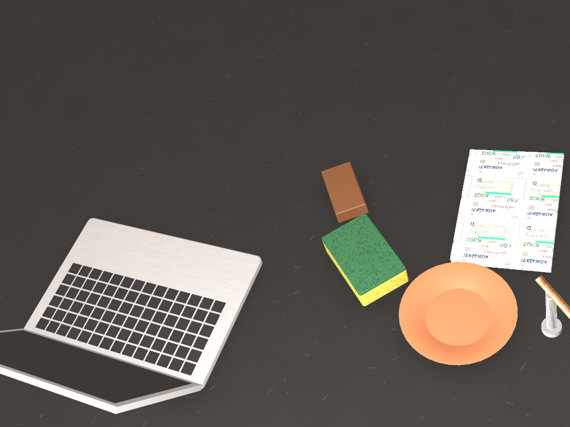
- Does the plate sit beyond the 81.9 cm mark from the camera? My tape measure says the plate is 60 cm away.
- no
